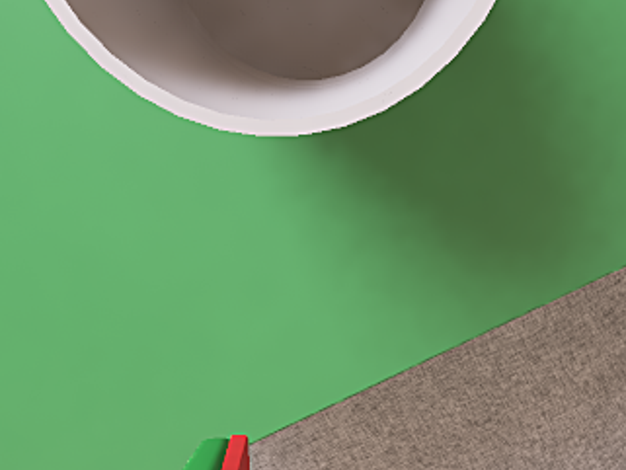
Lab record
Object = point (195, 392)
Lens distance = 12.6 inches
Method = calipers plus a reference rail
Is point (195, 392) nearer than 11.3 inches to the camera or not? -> No
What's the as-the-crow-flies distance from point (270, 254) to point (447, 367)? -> It comes to 41 inches.
